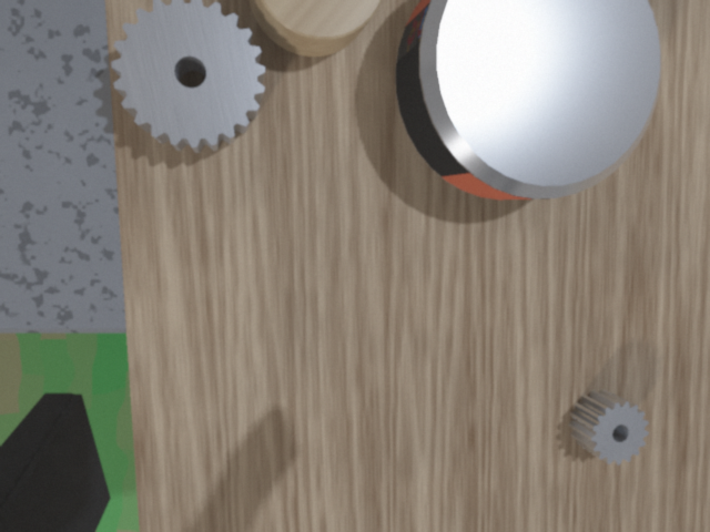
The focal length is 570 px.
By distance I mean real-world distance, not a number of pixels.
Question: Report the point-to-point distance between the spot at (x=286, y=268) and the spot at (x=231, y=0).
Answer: around 0.09 m

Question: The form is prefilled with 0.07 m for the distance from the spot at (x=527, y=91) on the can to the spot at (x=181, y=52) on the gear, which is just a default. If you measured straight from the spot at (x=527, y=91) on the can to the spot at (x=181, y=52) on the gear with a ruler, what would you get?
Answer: around 0.11 m

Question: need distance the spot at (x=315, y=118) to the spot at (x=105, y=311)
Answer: around 0.1 m

